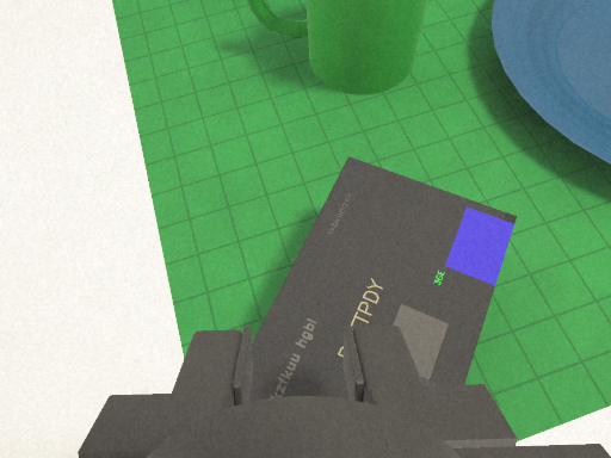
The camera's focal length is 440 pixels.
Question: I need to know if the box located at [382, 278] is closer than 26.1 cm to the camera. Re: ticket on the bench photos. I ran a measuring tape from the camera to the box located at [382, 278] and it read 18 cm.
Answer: Yes.

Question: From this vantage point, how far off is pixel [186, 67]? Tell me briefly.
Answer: 31.1 cm.

